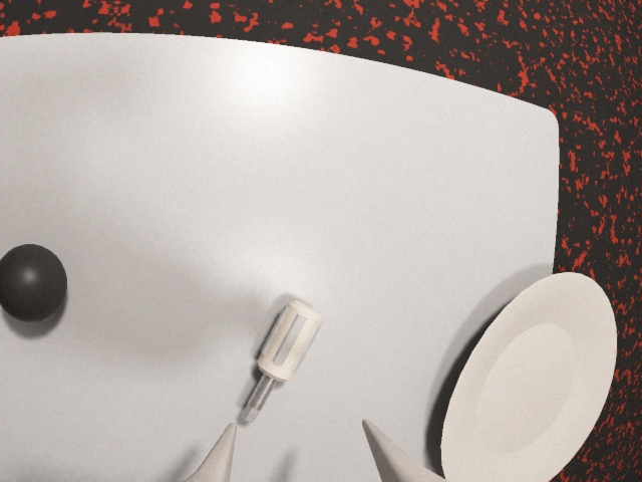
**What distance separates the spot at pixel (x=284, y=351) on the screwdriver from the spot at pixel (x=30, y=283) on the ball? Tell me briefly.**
Looks like 5.5 inches.

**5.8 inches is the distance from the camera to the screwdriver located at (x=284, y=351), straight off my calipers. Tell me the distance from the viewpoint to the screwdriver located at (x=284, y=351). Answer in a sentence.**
I'll go with the given 5.8 inches.

